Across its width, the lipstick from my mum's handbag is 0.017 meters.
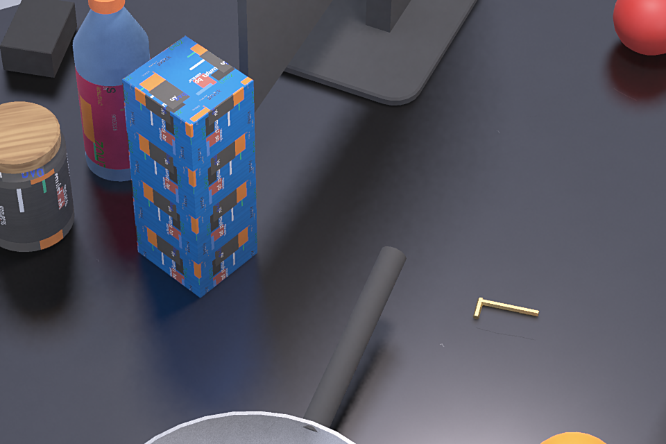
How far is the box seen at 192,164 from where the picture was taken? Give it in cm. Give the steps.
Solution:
Physical size ≈ 10.2 cm
Opposite edges: (130, 172), (254, 161)
Apparent size = √((254 − 130)² + (172 − 161)²) = 124 px
Focal length ≈ 1920 px
Distance from the camera = focal length × physical size / apparent size = 1920 × 10.2 / 124 = 157.9 cm
